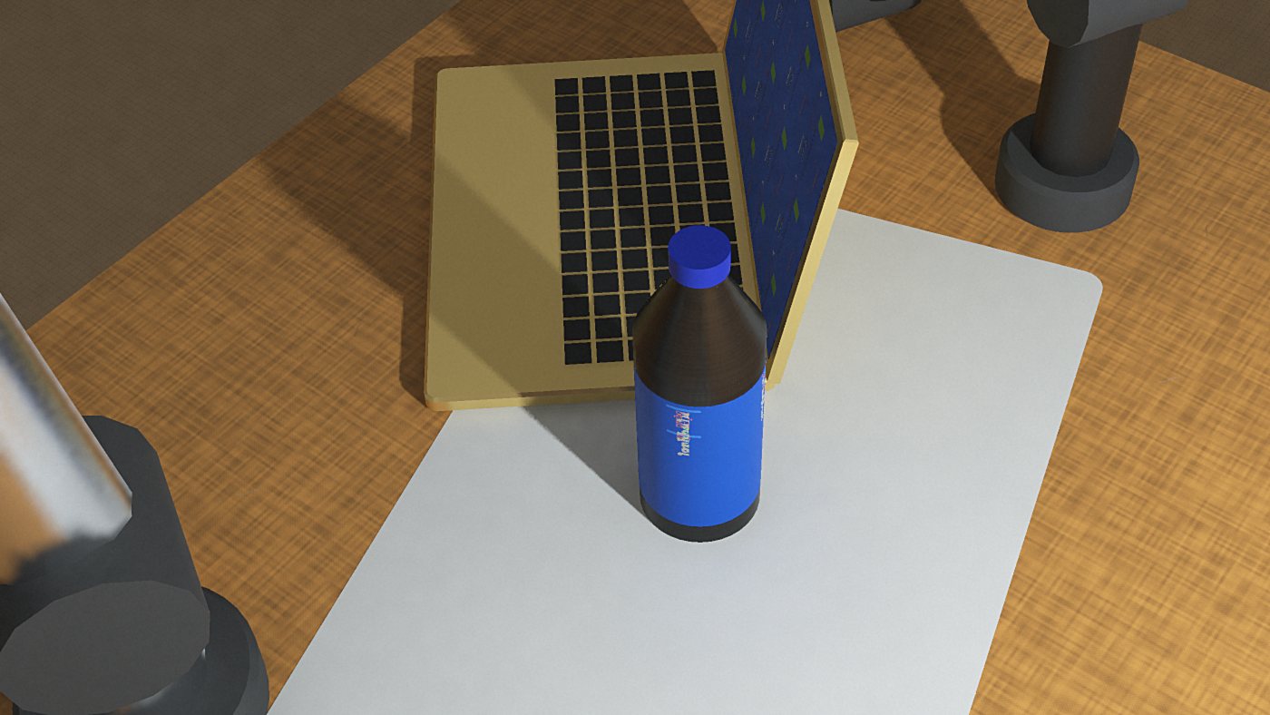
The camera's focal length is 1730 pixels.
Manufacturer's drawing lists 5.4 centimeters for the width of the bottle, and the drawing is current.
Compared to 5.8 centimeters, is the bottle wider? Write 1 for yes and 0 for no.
0
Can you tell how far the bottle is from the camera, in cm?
70.3 centimeters
